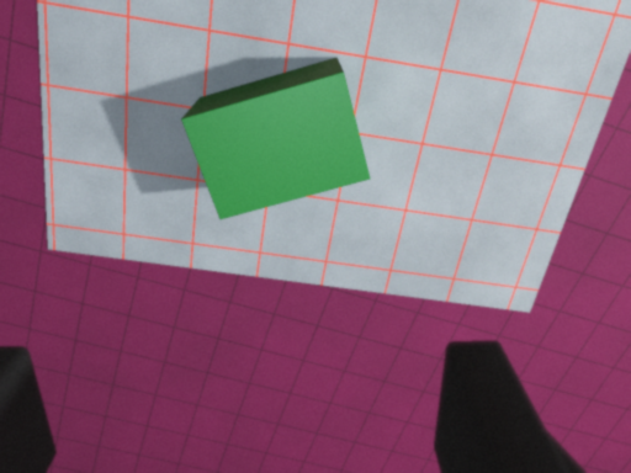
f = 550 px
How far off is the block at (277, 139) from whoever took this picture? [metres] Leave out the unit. 0.25
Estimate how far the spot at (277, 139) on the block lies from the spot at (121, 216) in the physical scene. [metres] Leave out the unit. 0.12
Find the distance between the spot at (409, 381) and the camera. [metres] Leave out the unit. 0.37
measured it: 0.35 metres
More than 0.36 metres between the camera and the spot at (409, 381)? No
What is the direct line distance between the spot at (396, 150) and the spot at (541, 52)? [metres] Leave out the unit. 0.08
